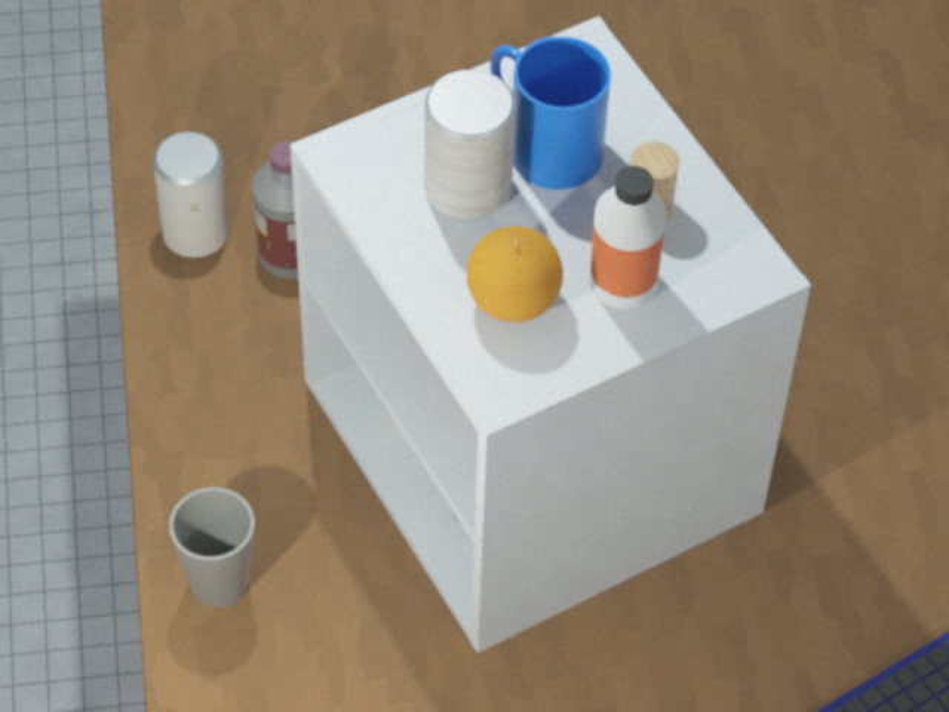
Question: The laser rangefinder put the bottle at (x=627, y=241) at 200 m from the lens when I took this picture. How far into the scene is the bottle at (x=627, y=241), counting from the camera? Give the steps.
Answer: 200 m can't be right, so I'll go by the picture.
True size ≈ 5.4 cm
Edges: (594, 233), (662, 241)
Size in pixels = √((662 - 594)² + (241 - 233)²) = 68 px
Focal length ≈ 2580 px
Depth = focal length × true size / size in pixels = 2580 × 5.4 / 68 = 204.9 cm
